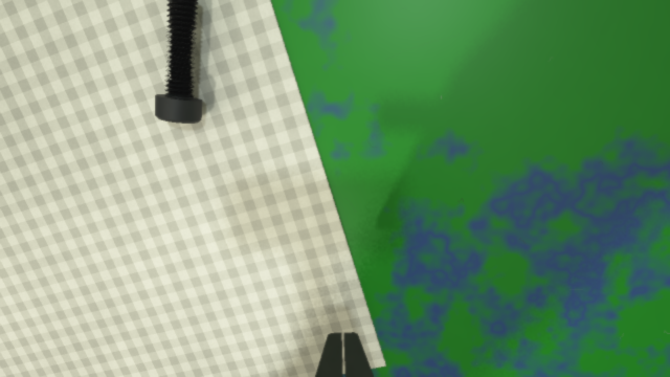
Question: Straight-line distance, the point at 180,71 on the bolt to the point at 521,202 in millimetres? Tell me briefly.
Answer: They're about 156mm apart.

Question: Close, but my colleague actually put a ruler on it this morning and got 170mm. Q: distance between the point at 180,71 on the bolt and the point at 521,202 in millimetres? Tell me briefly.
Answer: I get 170mm.

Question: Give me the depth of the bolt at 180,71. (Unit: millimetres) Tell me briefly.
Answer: It's 169mm away.

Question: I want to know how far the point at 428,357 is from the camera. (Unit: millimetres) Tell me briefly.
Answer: The depth is 212mm.

